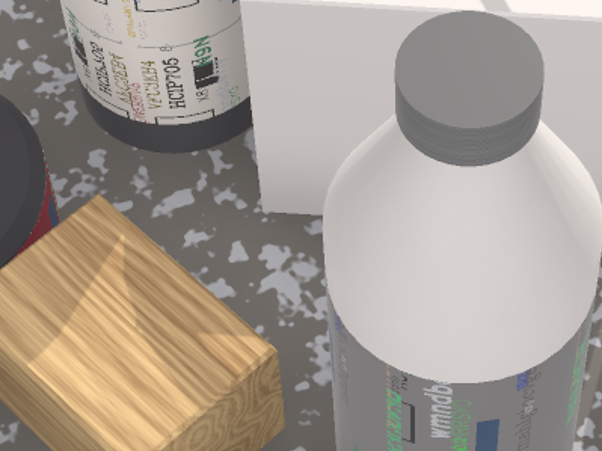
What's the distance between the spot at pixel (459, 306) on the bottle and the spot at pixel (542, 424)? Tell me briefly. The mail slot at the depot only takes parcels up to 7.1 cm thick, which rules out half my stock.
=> Around 6.1 cm.
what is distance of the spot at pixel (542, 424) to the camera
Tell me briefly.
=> That's 45.9 cm.
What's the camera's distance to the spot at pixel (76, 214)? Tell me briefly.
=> It's roughly 53.5 cm from the lens.
